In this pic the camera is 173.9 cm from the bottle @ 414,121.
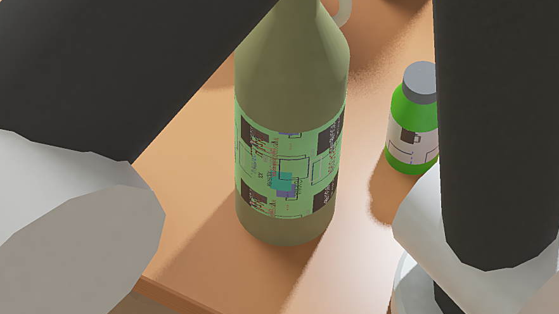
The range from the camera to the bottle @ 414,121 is 173.9 cm.
